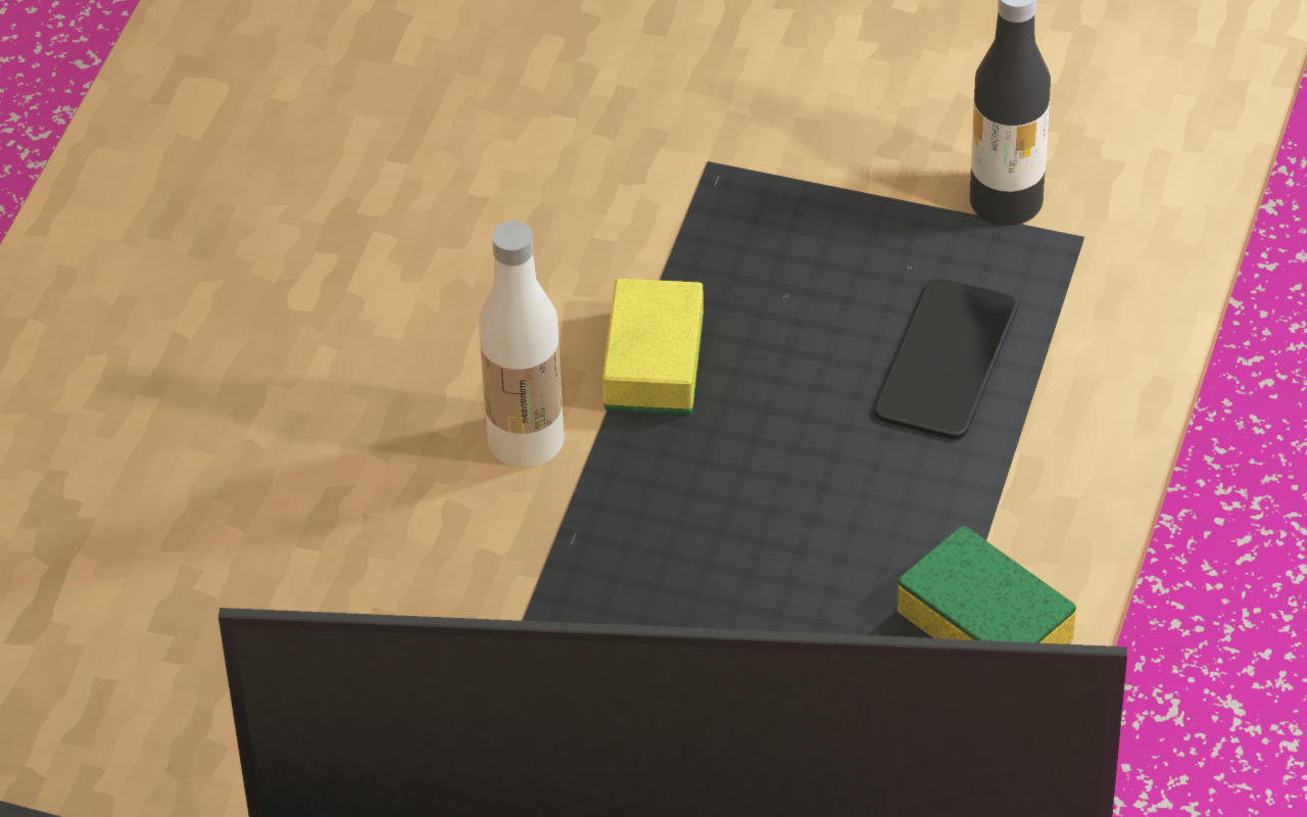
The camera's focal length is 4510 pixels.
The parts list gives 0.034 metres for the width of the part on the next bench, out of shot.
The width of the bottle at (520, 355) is 0.06 metres.
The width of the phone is 0.08 metres.
